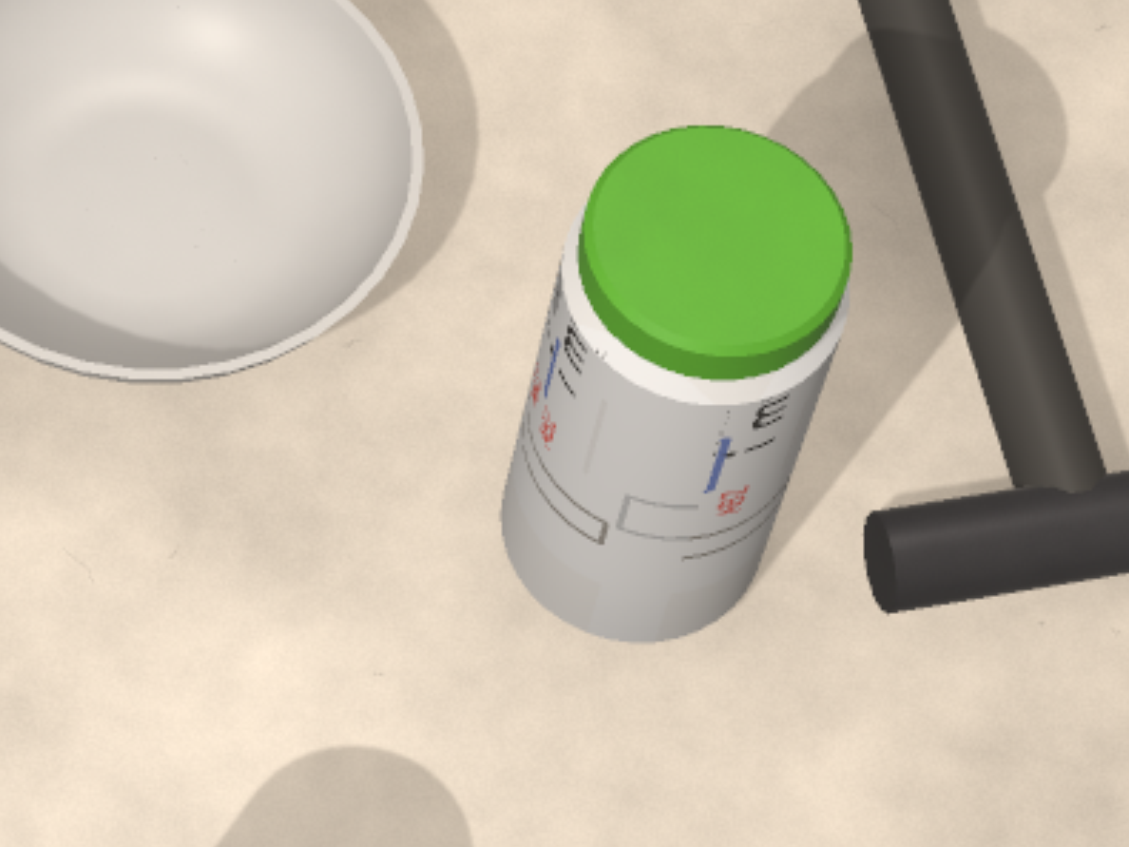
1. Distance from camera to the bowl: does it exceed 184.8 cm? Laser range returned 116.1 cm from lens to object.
Nope
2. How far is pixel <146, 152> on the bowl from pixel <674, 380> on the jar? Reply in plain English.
Going straight from pixel <146, 152> on the bowl to pixel <674, 380> on the jar covers 22.2 cm.
